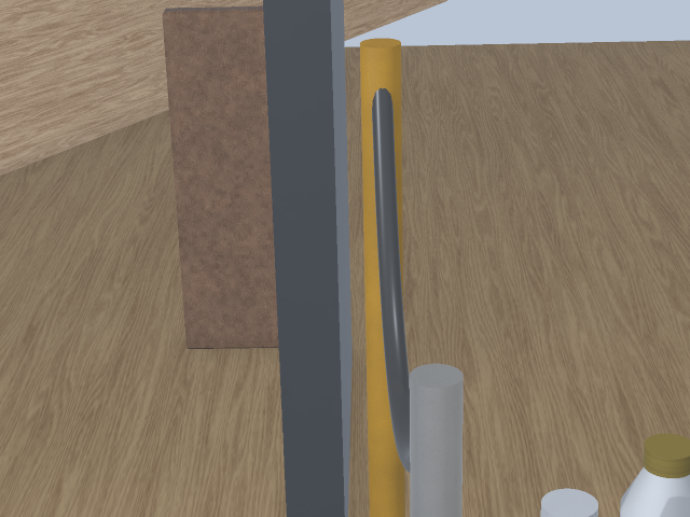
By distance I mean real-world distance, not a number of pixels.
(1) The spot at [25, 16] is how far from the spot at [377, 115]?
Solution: About 337 cm.
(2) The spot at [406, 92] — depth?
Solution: About 456 cm from the camera.
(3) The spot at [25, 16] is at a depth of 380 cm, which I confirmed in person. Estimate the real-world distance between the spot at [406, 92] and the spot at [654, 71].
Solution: 84 cm
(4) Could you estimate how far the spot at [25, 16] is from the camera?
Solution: From what you told me, 380 cm.
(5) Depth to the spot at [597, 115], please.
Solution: Depth: 422 cm.
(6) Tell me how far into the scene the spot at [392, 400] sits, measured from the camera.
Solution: It's 59 cm away.
